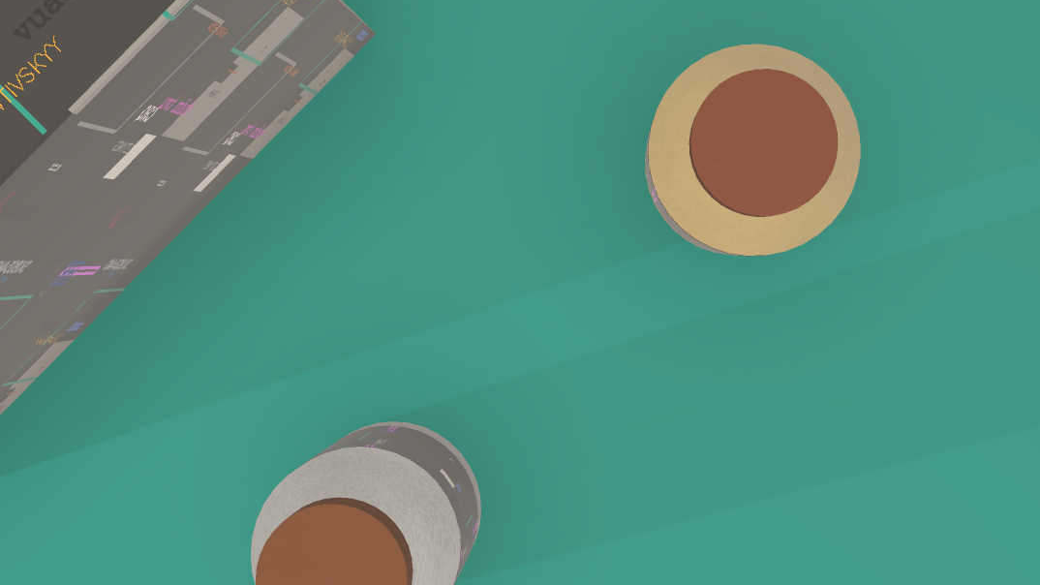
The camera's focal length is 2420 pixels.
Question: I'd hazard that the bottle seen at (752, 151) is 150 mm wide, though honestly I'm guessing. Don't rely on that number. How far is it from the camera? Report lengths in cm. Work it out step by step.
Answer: Actual span ≈ 4.6 cm
Edges: (649, 135), (858, 165)
Span in the image = √((858 - 649)² + (165 - 135)²) = 211 px
Depth = focal length · actual span / span in the image = 2420 · 4.6 / 211 = 52.8 cm
